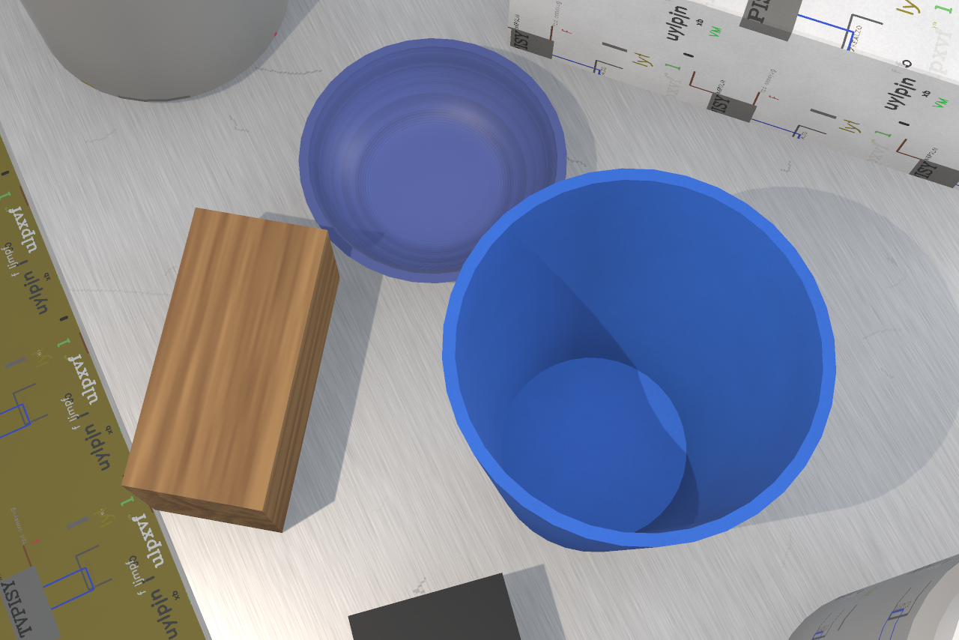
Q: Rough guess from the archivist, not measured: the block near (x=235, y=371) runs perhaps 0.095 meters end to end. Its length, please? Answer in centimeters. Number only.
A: 8.9
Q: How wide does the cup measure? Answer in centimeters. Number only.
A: 9
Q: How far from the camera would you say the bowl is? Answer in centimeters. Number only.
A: 42.3
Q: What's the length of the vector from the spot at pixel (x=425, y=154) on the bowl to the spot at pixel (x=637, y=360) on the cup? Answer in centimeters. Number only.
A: 9.9
